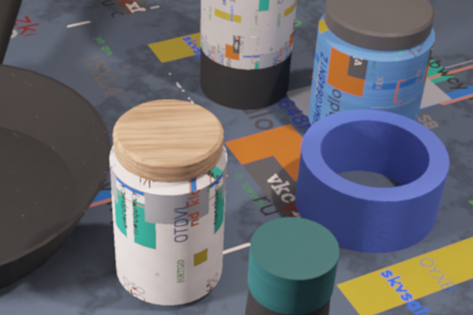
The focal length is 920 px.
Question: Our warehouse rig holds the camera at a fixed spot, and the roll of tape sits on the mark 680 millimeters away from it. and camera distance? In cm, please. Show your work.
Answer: Depth: about 68.0 cm (given)
Answer: 68.0 cm
